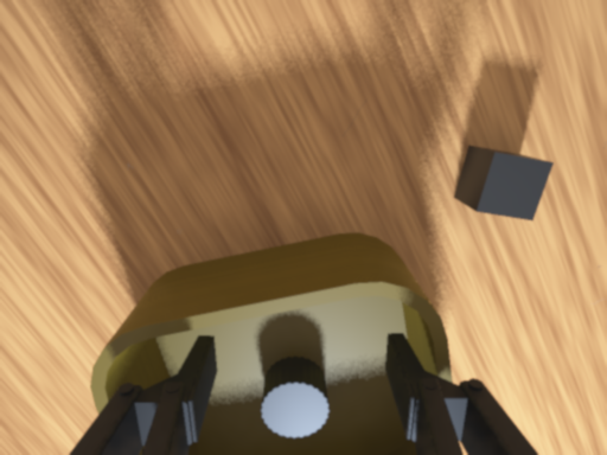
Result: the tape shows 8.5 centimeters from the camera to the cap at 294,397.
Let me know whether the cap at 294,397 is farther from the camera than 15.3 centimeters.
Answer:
No
